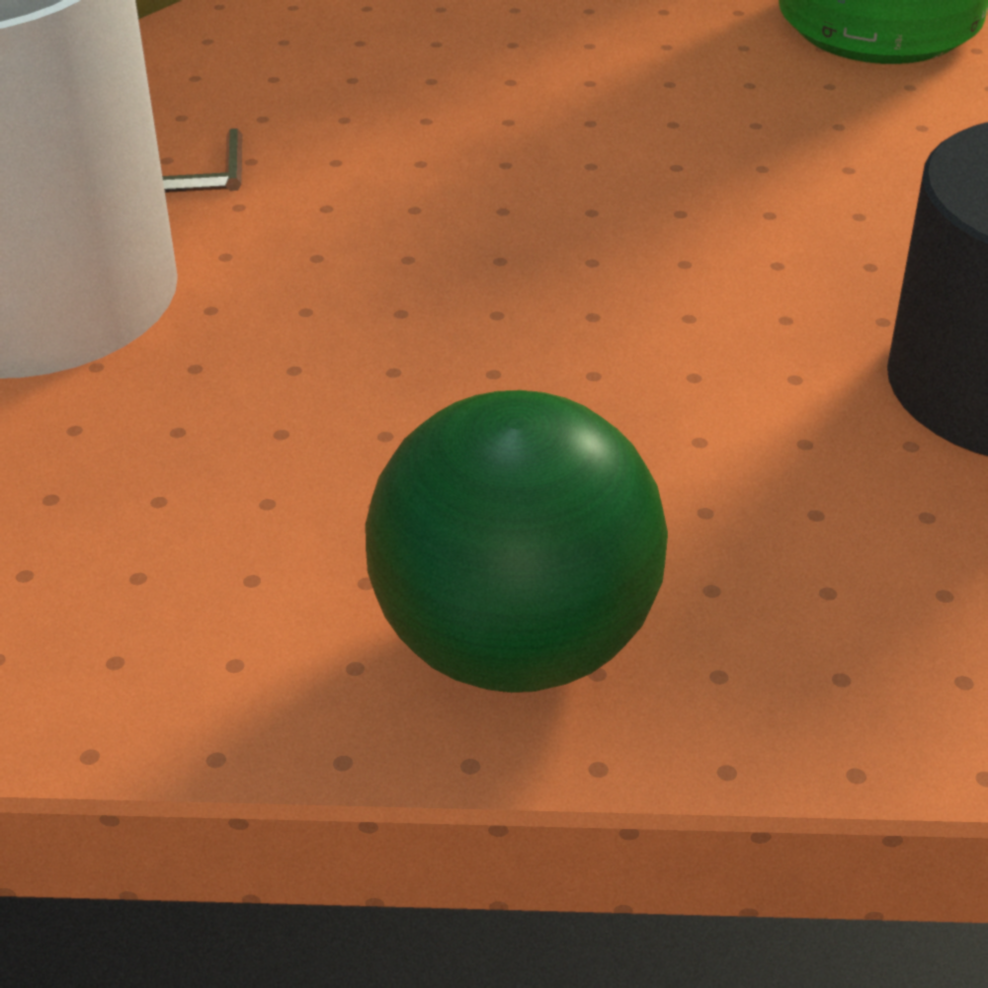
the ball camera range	29.5 cm
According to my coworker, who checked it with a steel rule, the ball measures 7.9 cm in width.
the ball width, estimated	7.9 cm
